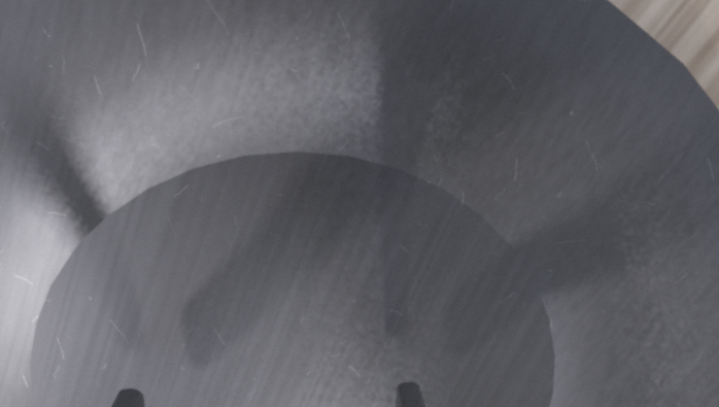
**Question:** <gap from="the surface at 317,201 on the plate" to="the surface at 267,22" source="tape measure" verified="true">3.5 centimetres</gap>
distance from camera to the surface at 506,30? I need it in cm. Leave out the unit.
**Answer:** 10.8

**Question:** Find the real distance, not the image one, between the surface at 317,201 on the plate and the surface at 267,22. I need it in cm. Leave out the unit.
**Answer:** 3.5

